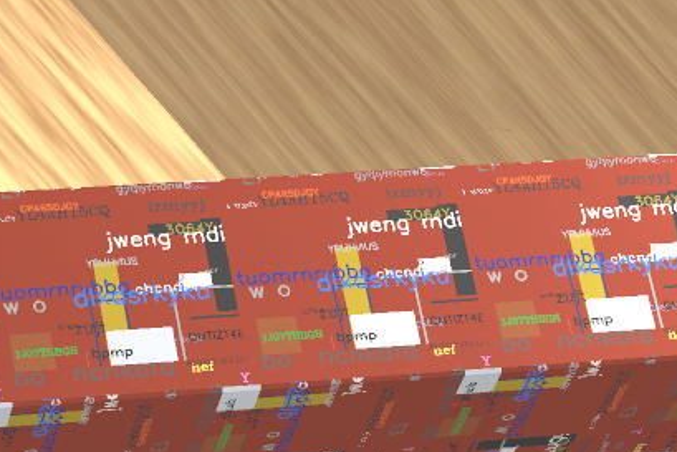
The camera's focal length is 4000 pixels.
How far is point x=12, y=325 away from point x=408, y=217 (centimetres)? The direct distance between point x=12, y=325 and point x=408, y=217 works out to 9.1 cm.
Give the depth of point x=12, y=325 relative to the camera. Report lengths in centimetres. Point x=12, y=325 has a depth from the camera of 82.5 cm.
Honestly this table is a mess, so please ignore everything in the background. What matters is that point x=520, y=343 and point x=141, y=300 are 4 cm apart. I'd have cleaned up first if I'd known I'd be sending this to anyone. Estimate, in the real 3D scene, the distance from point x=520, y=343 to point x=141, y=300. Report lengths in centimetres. In the real scene, point x=520, y=343 and point x=141, y=300 are separated by 4 cm, point to point.
